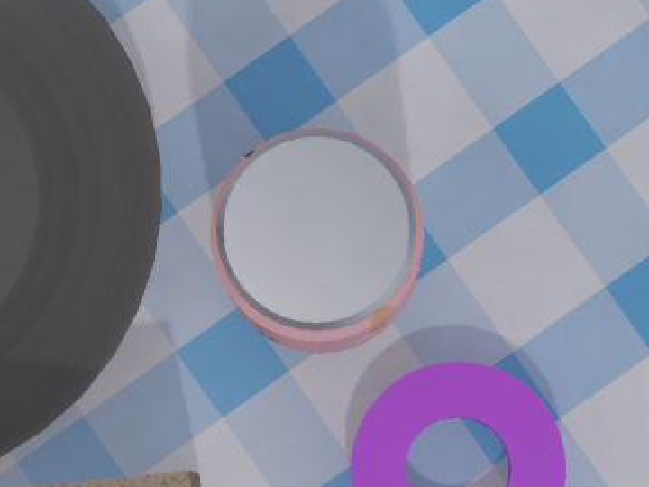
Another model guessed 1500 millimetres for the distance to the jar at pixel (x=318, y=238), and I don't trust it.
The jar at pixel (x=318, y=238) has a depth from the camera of 1179 millimetres.
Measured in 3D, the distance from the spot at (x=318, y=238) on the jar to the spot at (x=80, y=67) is 135 millimetres.
